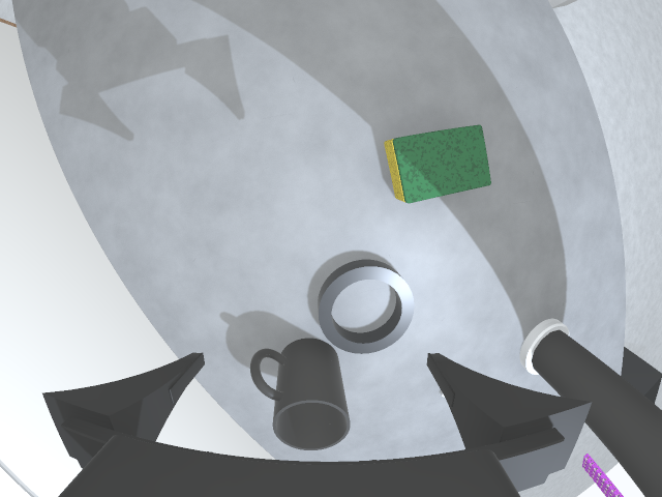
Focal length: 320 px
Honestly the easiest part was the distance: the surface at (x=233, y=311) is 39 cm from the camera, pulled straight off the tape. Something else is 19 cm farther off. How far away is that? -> 58 cm
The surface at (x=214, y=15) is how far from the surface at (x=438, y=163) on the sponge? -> 31.9 cm
